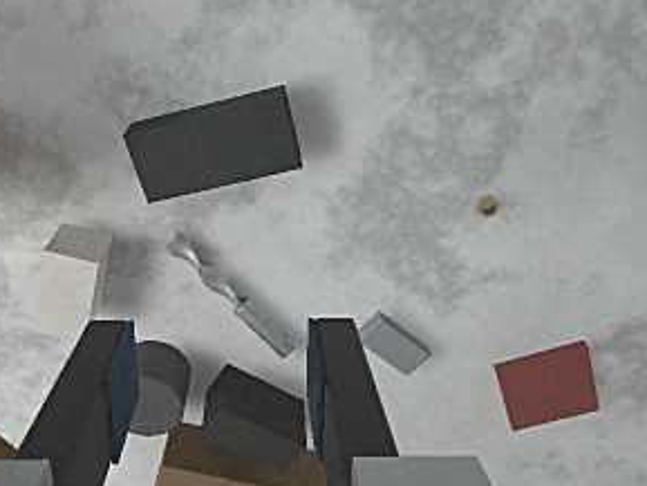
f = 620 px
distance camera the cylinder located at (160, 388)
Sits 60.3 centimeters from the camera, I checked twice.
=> 60.3 centimeters
